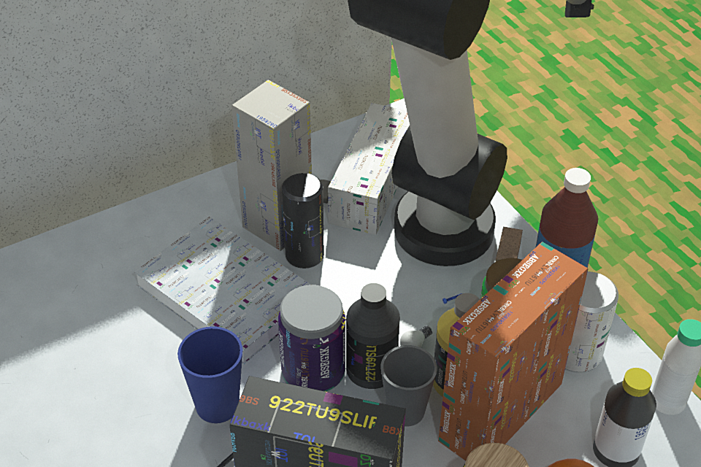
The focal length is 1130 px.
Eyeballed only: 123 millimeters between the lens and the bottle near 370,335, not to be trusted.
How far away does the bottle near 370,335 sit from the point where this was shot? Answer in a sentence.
Relative to the camera, the bottle near 370,335 sits at a depth of 1318 millimeters.

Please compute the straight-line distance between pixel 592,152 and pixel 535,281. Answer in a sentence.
A straight line from pixel 592,152 to pixel 535,281 would be 1637 millimeters long.

